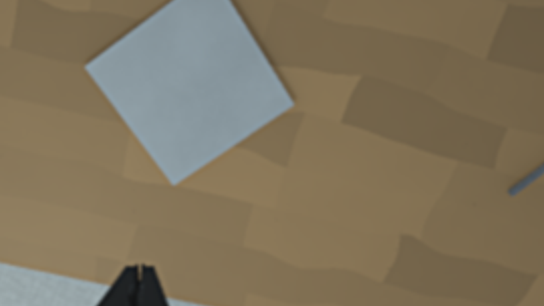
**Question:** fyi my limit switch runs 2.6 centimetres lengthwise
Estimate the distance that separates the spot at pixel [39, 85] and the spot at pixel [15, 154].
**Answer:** About 5.6 centimetres, straight-line.

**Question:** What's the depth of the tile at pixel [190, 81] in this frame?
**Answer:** 41.2 centimetres or so.

